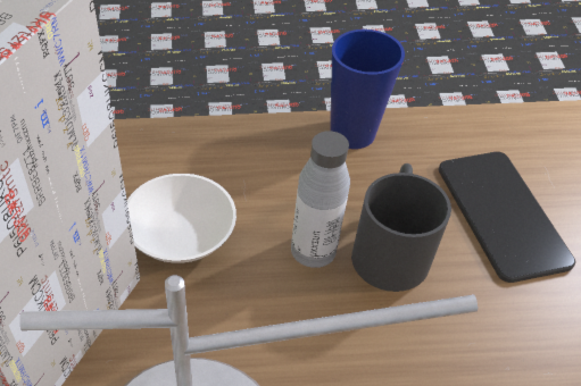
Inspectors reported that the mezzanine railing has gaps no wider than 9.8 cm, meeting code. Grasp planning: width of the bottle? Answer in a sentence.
The span of the bottle from edge to edge is 4.2 cm.
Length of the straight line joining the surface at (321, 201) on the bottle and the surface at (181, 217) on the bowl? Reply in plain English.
Straight-line distance, the surface at (321, 201) on the bottle to the surface at (181, 217) on the bowl: 16.5 cm.
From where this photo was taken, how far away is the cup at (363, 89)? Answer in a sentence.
Relative to the camera, the cup at (363, 89) sits at a depth of 70.1 cm.
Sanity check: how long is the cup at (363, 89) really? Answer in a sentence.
The true length of the cup at (363, 89), not its pixel size, is 11.9 cm.
